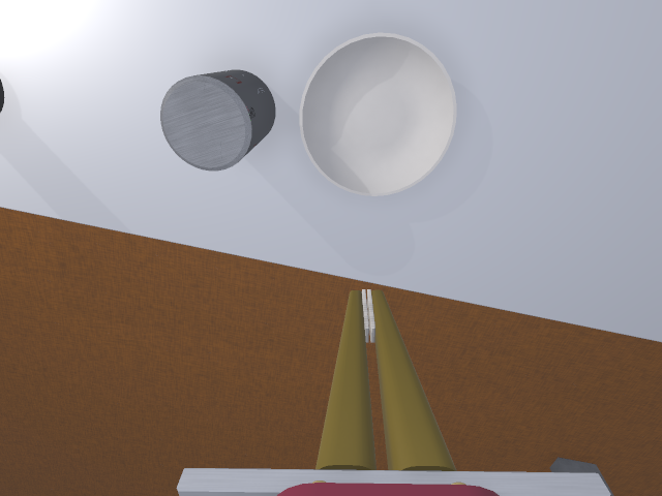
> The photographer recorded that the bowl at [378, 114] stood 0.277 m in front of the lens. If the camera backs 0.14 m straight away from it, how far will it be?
0.417 m
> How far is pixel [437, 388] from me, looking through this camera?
around 1.003 m
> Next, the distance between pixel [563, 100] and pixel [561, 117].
around 0.011 m
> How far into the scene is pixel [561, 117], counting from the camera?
around 0.273 m
